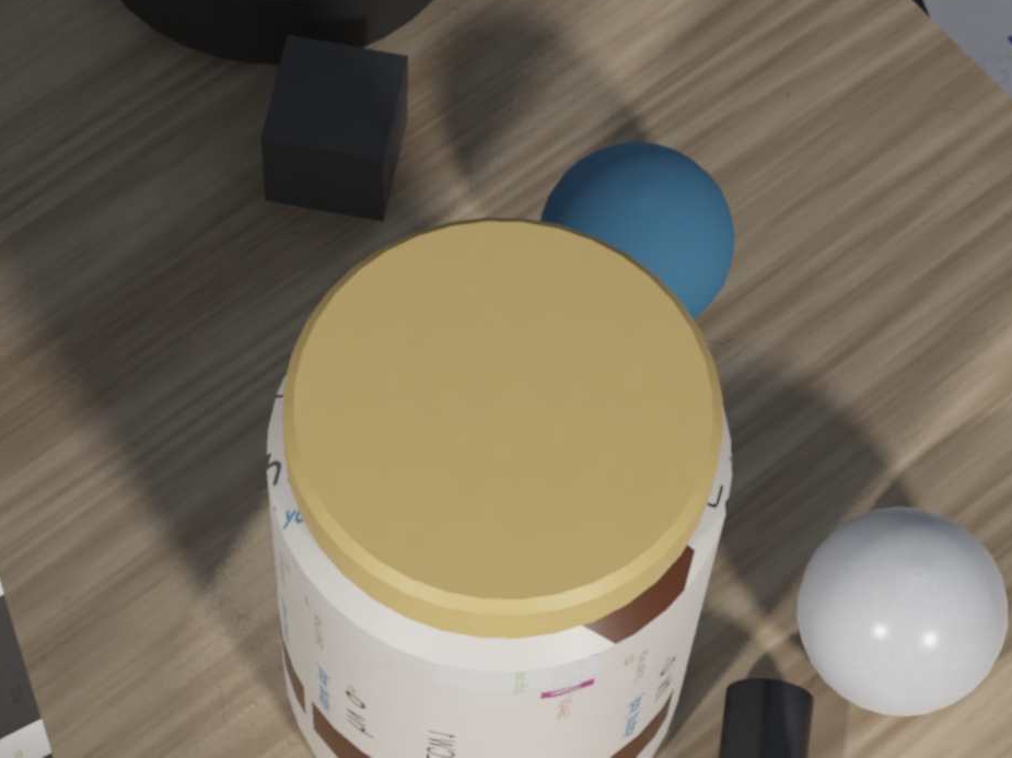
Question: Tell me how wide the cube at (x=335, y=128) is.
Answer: 3.1 centimeters

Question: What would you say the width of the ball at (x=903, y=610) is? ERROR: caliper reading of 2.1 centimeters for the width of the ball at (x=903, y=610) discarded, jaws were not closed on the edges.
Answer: 4.2 centimeters

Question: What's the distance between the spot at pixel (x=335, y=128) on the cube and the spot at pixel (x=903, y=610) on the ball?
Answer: 16.6 centimeters

